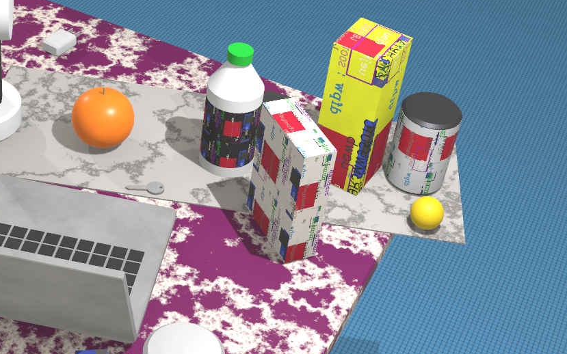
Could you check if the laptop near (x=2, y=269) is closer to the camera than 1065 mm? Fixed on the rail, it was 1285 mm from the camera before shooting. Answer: No.
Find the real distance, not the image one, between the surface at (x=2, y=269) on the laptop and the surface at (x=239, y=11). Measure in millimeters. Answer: ~3053 mm.
